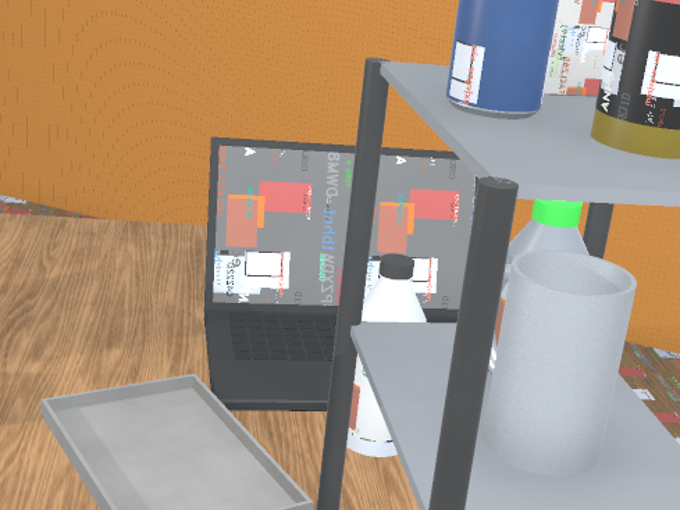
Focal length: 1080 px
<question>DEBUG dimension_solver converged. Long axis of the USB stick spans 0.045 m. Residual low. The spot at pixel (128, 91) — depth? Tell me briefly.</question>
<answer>3.281 m.</answer>
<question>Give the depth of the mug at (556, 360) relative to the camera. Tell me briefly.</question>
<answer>0.575 m.</answer>
